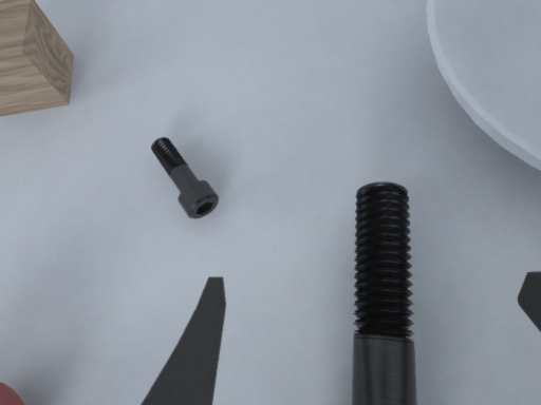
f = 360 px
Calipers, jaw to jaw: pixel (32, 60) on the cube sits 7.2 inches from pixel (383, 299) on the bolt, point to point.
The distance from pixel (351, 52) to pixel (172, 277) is 5.9 inches.
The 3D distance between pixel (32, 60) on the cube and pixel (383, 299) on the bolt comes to 7.2 inches.
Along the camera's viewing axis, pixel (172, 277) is 6 inches out.
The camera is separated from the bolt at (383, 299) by 4.6 inches.
